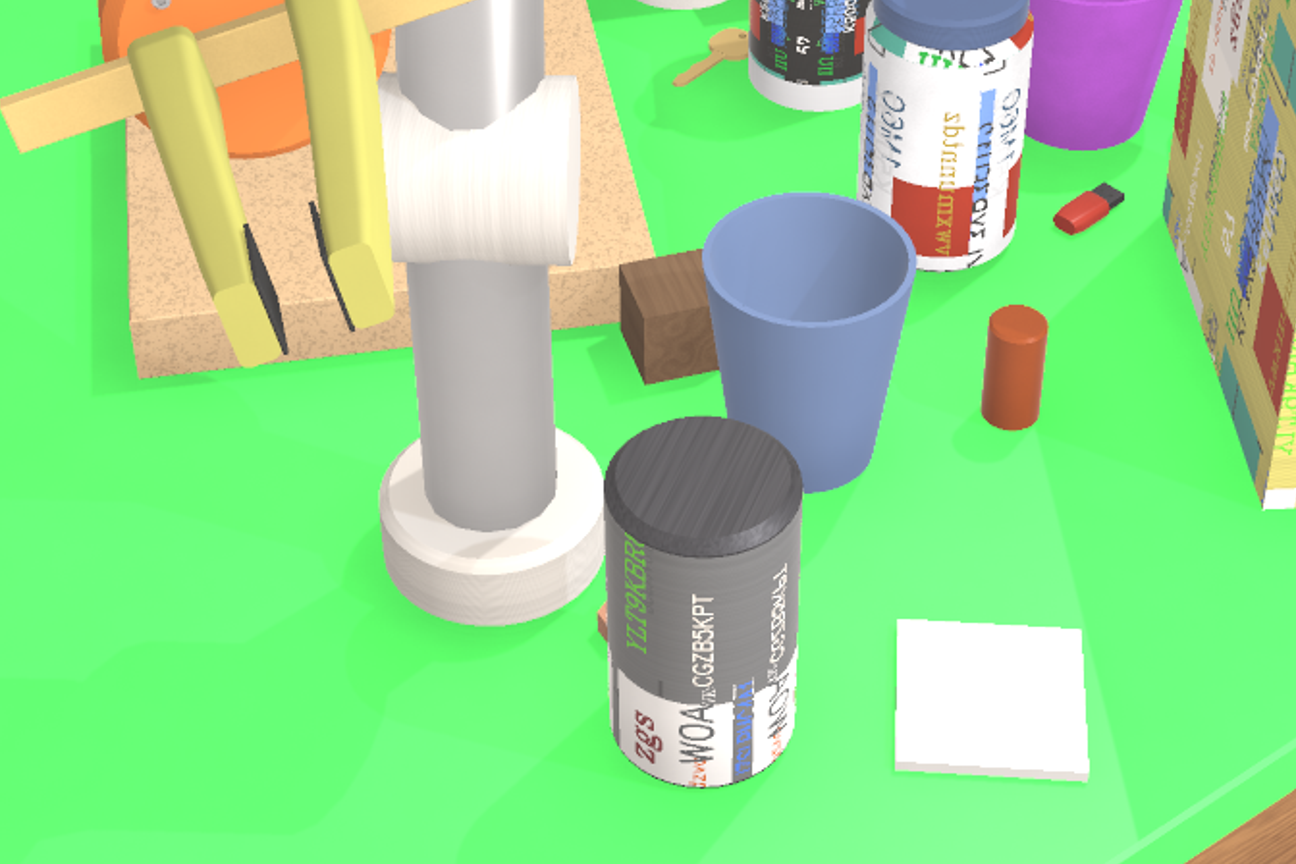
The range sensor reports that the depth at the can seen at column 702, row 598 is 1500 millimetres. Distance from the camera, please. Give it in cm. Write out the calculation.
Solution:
Depth = 150.0 cm (as stated)
There's nothing to calculate: the depth is 150.0 cm.
